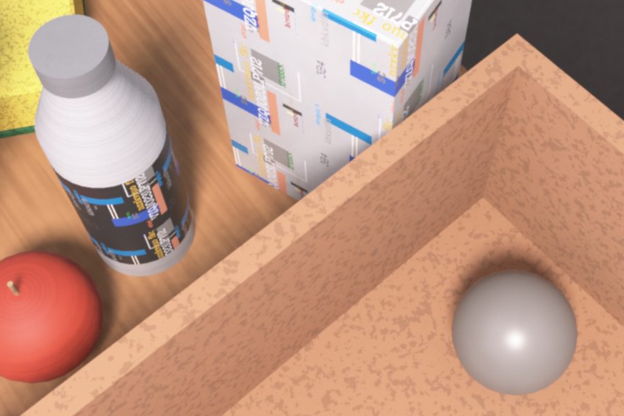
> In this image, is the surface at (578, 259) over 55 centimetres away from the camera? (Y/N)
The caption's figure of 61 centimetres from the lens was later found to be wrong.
N.
